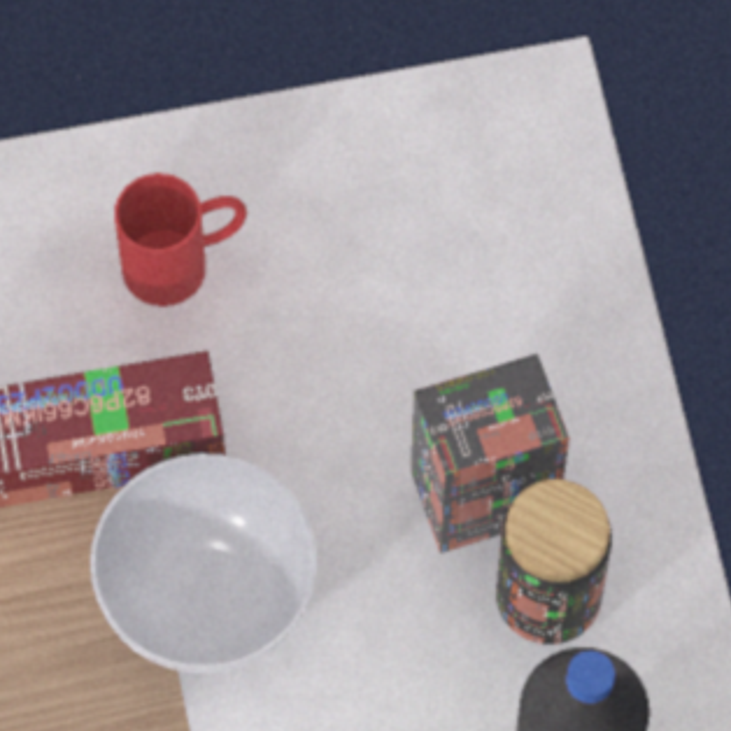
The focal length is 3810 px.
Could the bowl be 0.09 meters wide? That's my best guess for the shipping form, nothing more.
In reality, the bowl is 0.16 meters wide.
